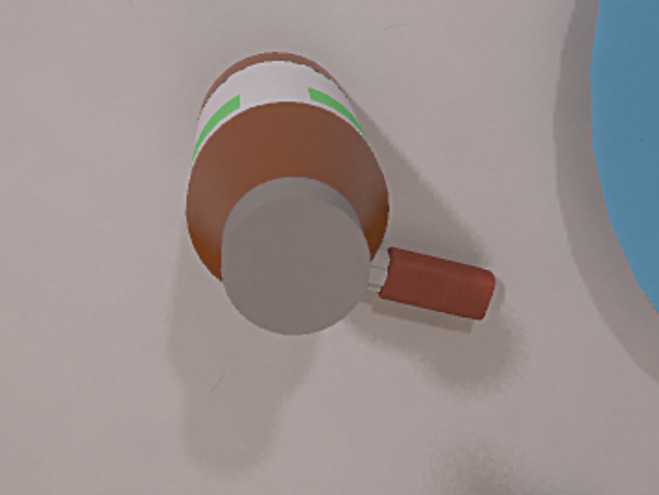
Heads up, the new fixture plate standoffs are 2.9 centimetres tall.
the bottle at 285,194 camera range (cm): 19.3
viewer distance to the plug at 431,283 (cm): 31
